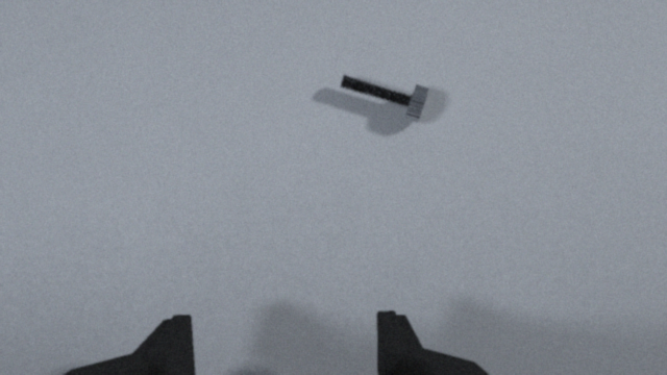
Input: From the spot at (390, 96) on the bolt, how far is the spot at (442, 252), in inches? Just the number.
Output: 2.5
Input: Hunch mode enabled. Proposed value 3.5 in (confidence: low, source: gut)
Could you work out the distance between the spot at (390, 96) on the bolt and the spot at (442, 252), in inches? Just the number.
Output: 2.5
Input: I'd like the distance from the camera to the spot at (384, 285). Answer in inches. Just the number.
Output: 8.1
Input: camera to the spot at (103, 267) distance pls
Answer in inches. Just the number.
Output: 8.1
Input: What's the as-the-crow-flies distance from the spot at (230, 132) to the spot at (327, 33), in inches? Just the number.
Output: 2.3
